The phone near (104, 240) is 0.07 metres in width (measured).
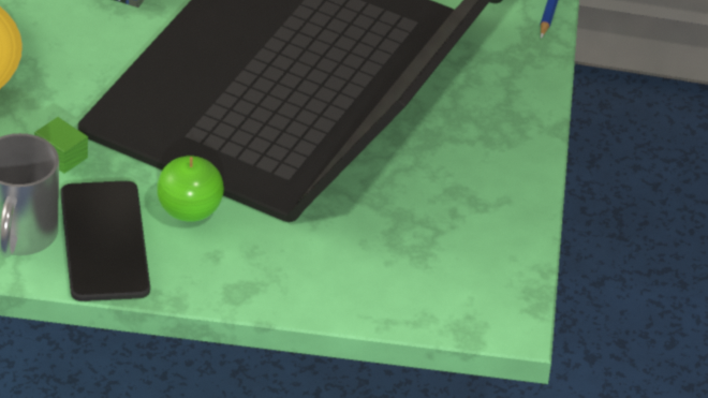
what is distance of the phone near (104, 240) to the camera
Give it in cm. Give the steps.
True size = 7.0 cm (your figure)
Edges: (65, 244), (143, 237)
Apparent size = √((143 − 65)² + (244 − 237)²) = 78 px
Focal length ≈ 3150 px
Depth = focal length × true size / apparent size = 3150 × 7.0 / 78 = 282.7 cm
